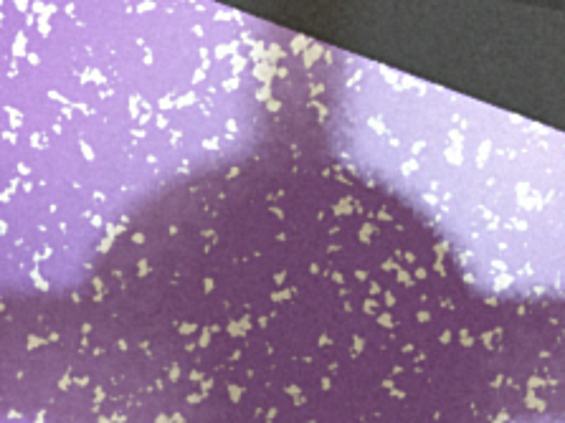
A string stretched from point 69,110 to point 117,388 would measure 4.8 cm.
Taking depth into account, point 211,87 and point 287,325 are 4.2 cm apart.
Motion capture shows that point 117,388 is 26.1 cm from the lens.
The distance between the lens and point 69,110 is 25.5 cm.
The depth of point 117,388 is 26.1 cm.
